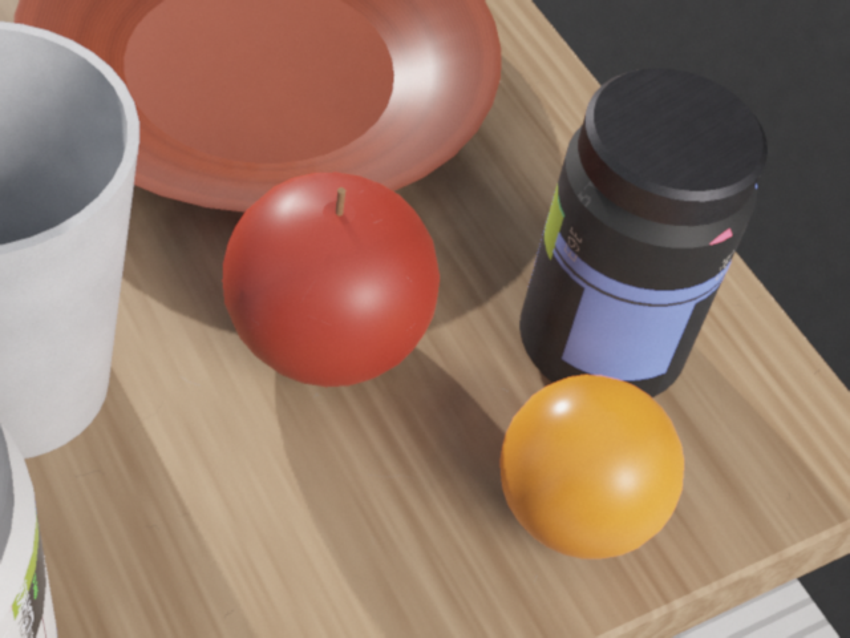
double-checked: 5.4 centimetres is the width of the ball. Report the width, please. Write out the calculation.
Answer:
Real span = 5.4 cm, as given
No estimate is needed, so the answer is 5.4 cm.
